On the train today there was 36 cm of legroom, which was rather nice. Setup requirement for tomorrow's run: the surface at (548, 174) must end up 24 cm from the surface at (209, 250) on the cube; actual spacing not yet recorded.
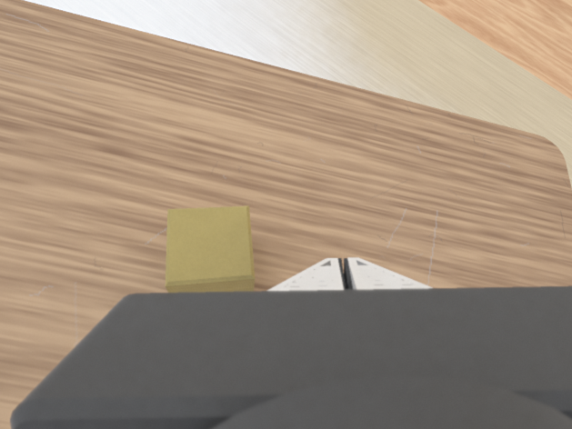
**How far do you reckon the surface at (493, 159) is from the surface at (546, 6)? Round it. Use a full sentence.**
The straight-line distance between the surface at (493, 159) and the surface at (546, 6) is 37 cm.

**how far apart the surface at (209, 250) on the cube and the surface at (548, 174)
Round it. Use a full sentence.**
A straight line from the surface at (209, 250) on the cube to the surface at (548, 174) would be 19 cm long.

